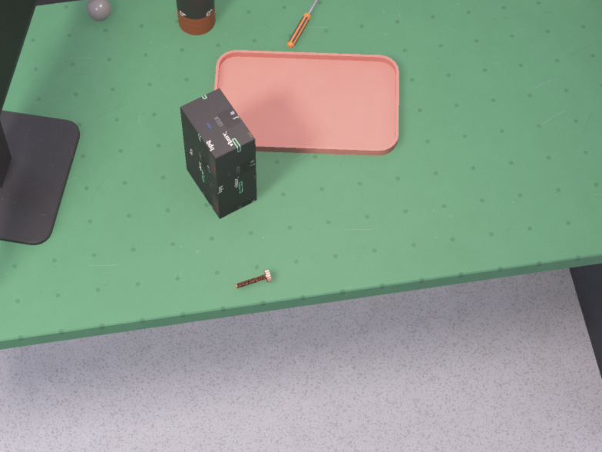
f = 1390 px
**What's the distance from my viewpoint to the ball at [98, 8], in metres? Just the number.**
2.21

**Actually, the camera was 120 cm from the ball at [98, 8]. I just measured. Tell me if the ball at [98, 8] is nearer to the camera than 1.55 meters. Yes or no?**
Yes

